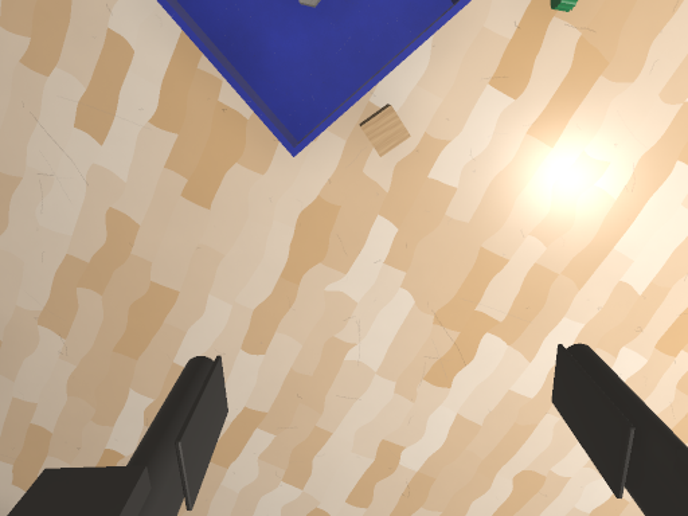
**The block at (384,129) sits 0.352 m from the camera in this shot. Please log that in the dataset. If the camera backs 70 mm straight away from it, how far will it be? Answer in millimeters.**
422 mm

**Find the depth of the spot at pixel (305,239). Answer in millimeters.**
about 407 mm

